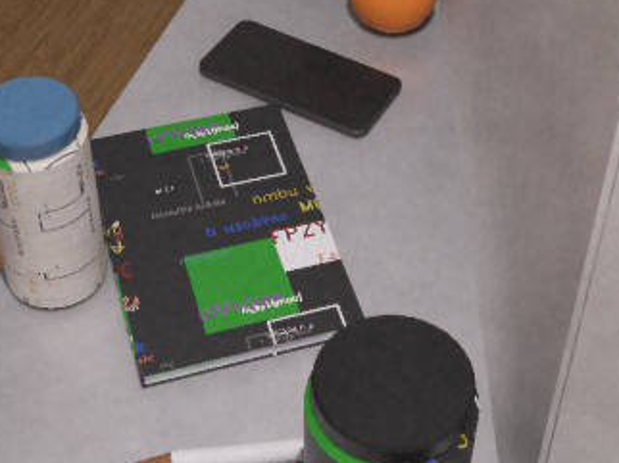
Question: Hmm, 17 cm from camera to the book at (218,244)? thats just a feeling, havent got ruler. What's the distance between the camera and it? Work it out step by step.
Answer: Physical size ~ 14.7 cm
Edge pixels: (111, 265), (322, 212)
Size in pixels = sqrt((322 - 111)**2 + (265 - 212)**2) = 218 px
Focal length ~ 1320 px
Depth = focal length * physical size / size in pixels = 1320 * 14.7 / 218 = 89.0 cm
